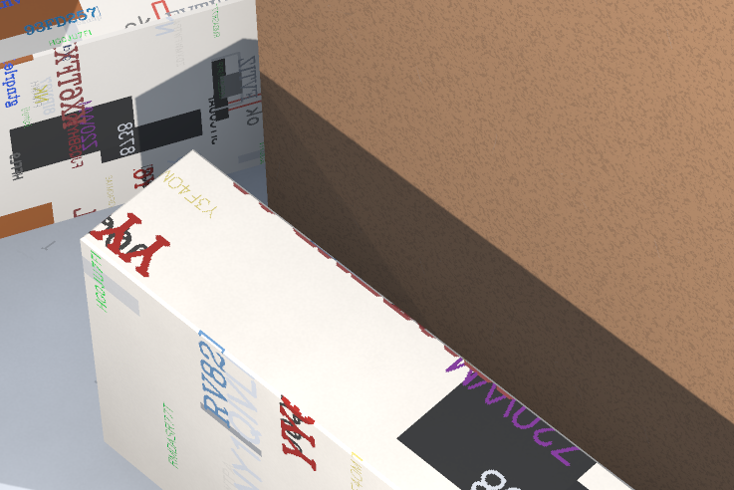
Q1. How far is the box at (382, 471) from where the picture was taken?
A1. 103.9 cm

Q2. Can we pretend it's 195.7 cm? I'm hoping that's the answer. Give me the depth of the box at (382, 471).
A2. 103.9 cm

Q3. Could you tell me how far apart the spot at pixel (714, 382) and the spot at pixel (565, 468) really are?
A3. 5.8 cm

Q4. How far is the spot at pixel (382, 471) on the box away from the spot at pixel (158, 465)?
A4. 11.4 cm

